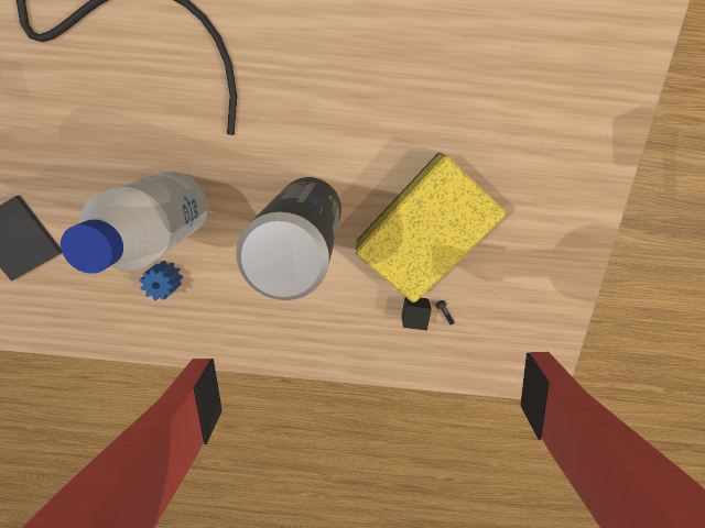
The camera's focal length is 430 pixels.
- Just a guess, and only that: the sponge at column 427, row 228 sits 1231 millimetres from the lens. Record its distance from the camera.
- Somewhere near 338 millimetres.
